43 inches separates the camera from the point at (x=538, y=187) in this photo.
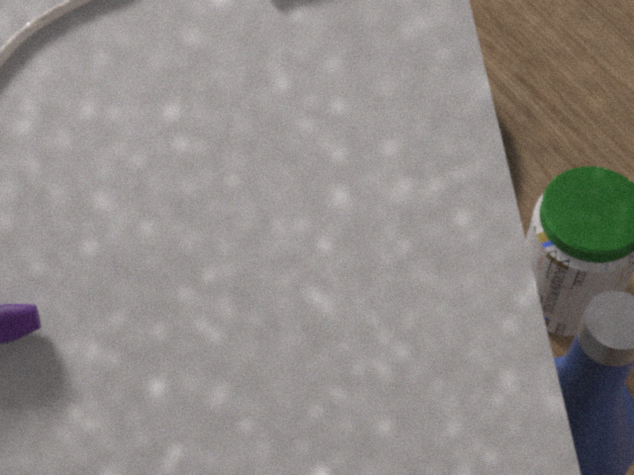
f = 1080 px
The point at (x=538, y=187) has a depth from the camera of 43 inches.
